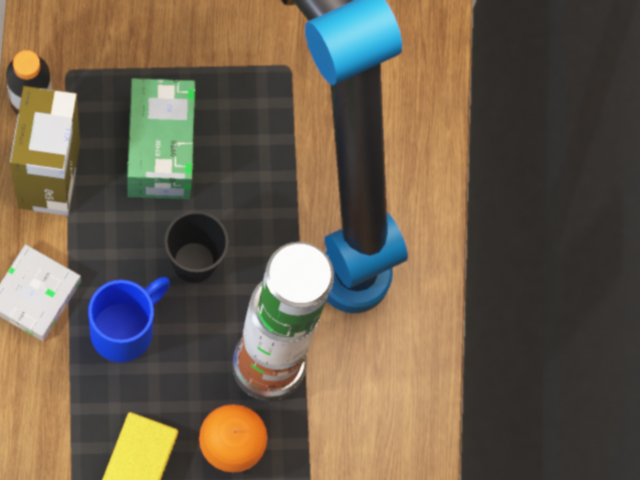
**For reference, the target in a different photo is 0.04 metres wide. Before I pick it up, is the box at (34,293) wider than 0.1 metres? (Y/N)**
N

